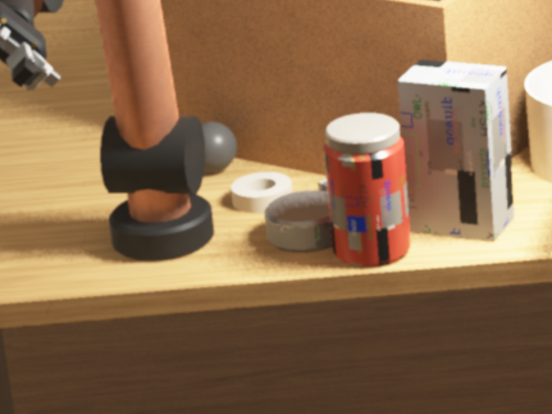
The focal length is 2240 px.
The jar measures 8cm across.
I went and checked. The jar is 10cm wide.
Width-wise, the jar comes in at 10cm.
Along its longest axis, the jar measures 19cm.
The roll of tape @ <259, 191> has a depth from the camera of 308cm.
